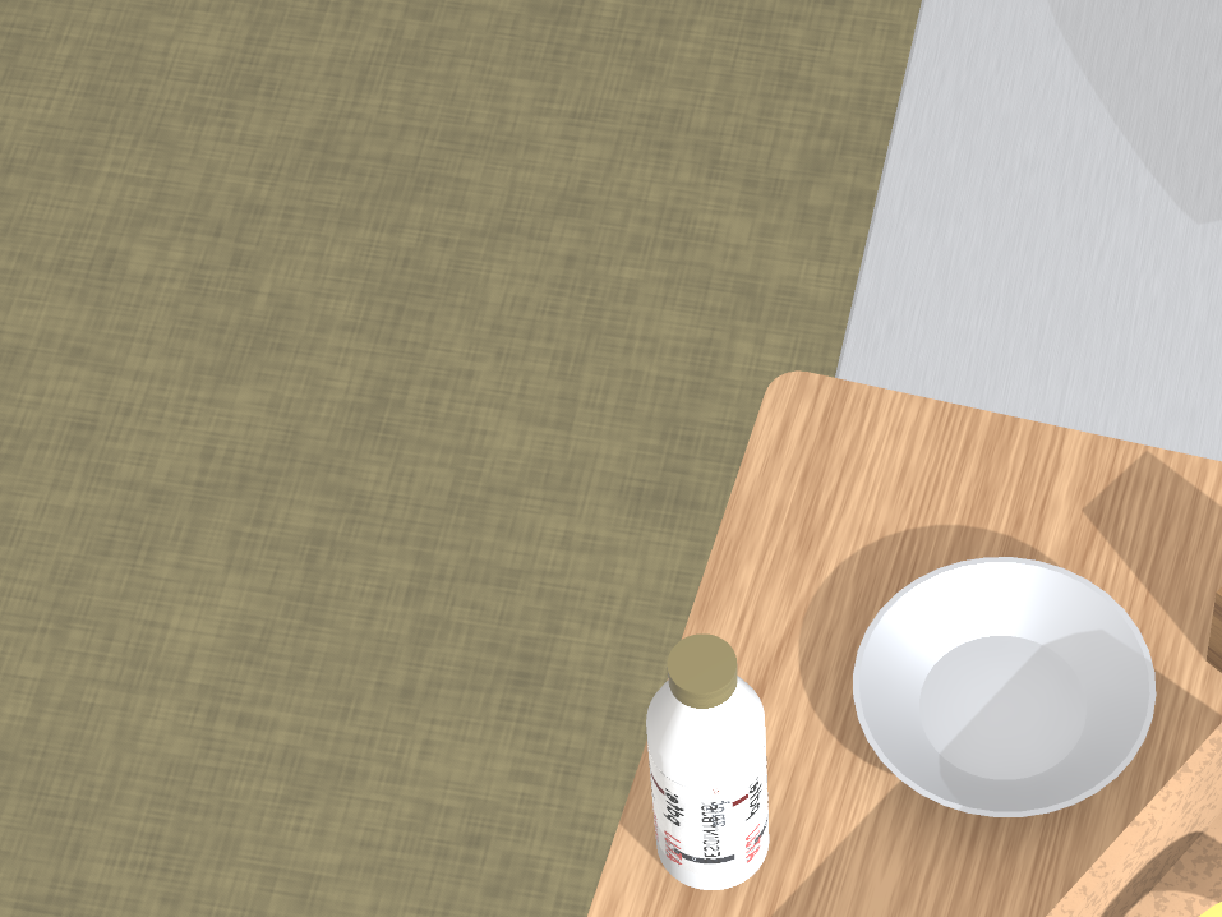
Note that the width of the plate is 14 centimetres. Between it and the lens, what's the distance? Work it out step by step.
Real size = 14.0 cm (given)
Opposite edges: (853, 687), (1154, 687)
Size in the image = 1154 - 853 = 301 px
Focal length: about 3870 px
Distance = focal length * real size / size in the image = 3870 * 14.0 / 301 = 180.0 cm
